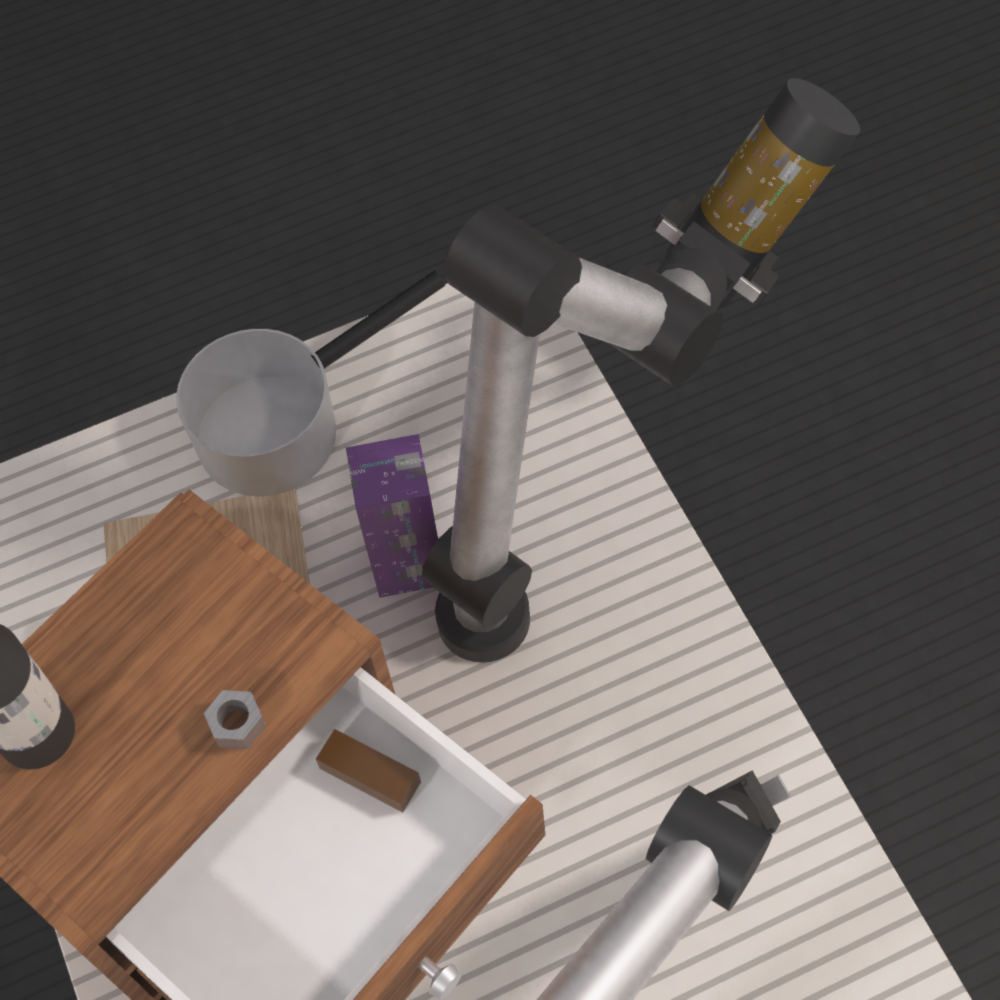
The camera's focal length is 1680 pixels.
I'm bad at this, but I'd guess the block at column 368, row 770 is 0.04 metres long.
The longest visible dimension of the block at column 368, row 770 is 0.08 metres.
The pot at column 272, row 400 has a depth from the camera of 1.99 metres.
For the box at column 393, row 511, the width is 0.07 metres.
